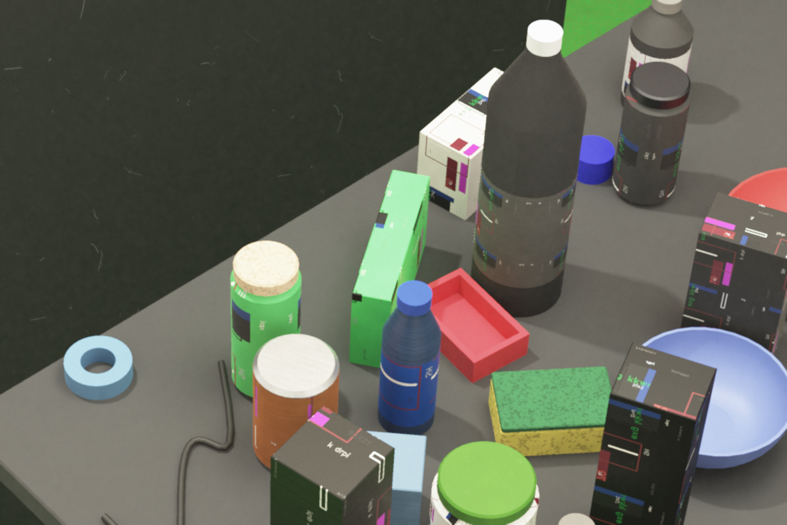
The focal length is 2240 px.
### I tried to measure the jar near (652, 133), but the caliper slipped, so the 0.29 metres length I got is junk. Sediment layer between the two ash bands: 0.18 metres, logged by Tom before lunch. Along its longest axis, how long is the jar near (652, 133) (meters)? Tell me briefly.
Probably 0.15 metres.

